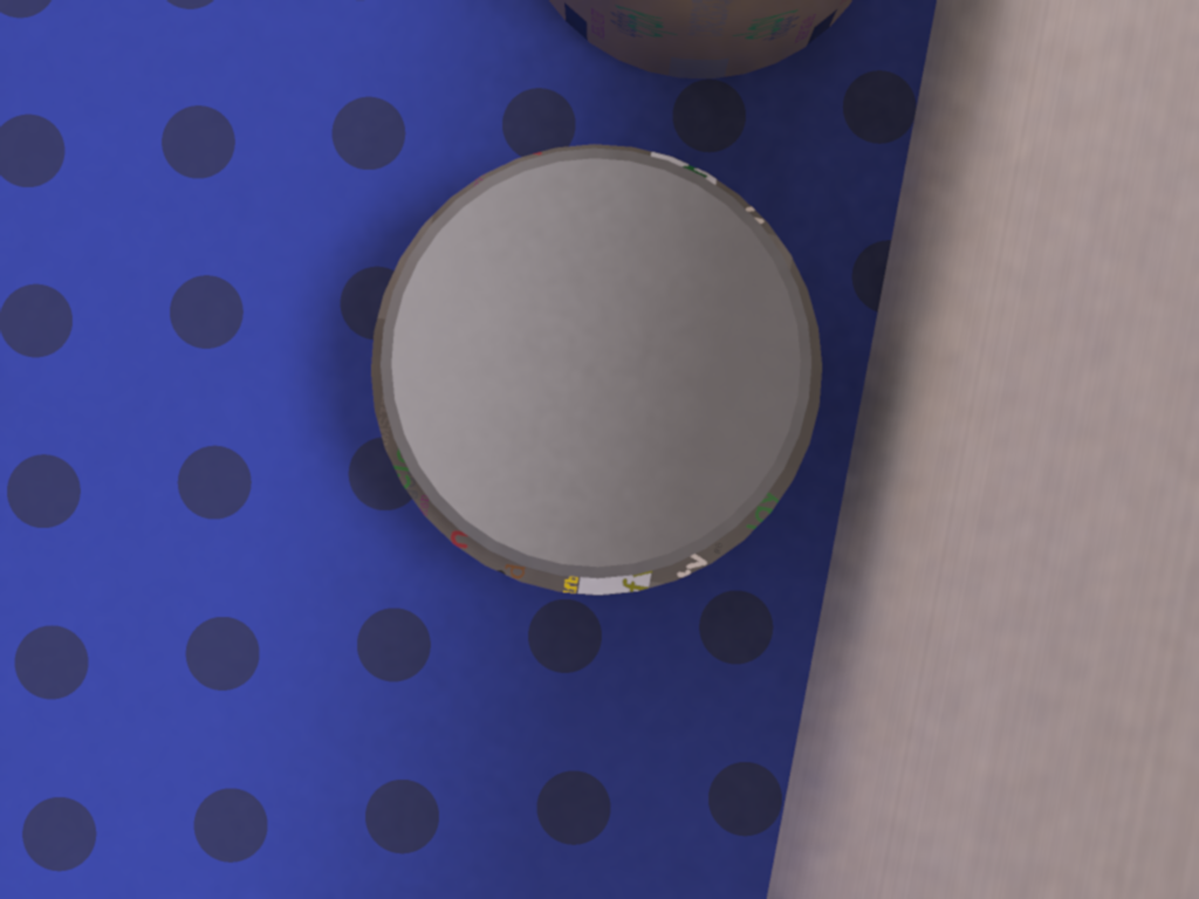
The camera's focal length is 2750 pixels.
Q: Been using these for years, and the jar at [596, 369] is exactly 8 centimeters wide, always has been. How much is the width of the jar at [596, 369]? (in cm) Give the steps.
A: Physical span: about 8.0 cm, as given
So the width is 8.0 cm.
